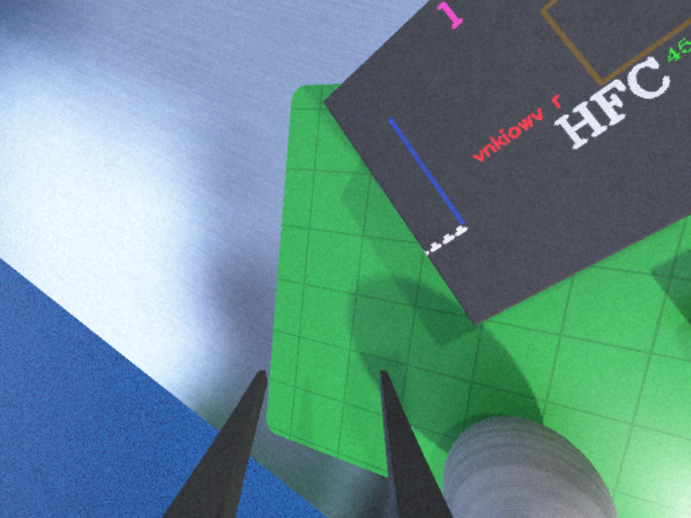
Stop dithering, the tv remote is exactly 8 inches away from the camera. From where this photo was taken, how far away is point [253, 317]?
8.8 inches
